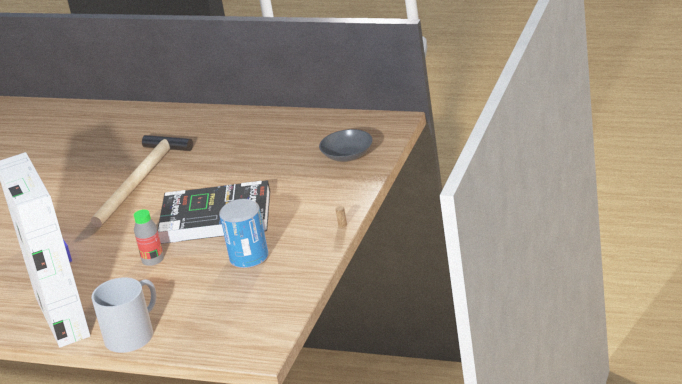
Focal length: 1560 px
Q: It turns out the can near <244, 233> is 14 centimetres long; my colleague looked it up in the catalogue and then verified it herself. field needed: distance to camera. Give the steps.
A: True span ≈ 14.0 cm (given)
Opposite edges: (237, 200), (250, 267)
Span in the image = √((250 − 237)² + (267 − 200)²) = 68 px
Depth = focal length × true span ÷ span in the image = 1560 × 14.0 ÷ 68 = 321.2 cm
